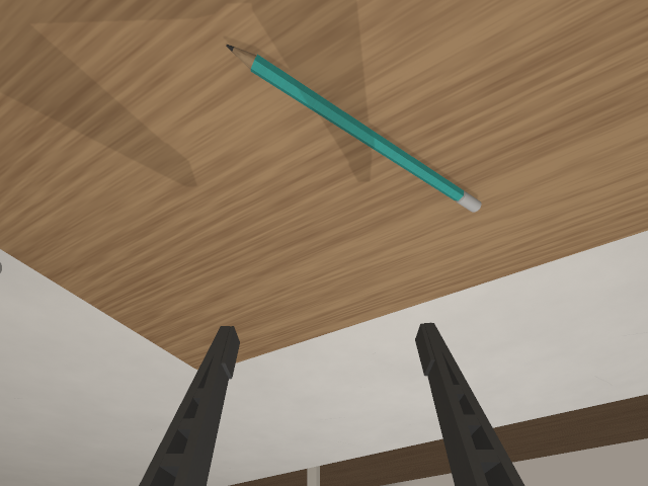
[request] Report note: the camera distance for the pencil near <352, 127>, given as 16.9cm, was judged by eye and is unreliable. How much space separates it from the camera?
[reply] about 13.9cm
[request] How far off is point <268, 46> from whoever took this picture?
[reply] about 12.4cm
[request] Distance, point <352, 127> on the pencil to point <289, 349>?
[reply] about 20.5cm
